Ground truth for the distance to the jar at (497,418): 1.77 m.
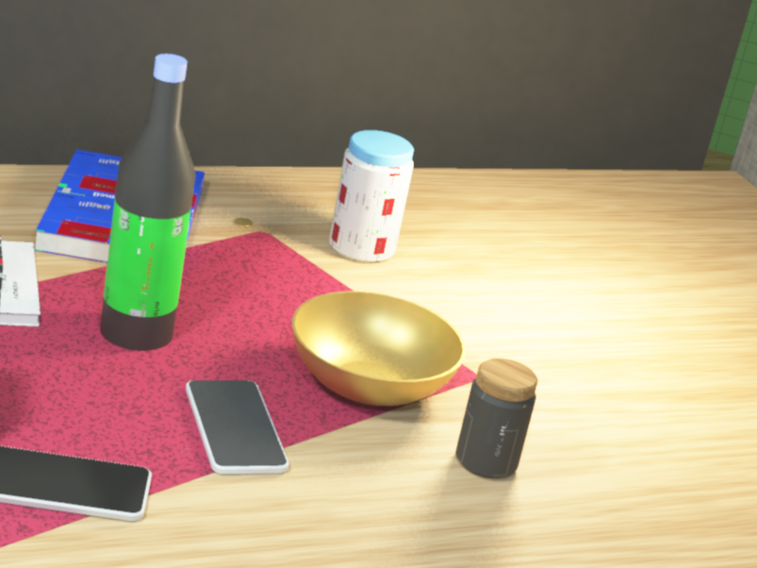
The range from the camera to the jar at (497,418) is 1.77 m.
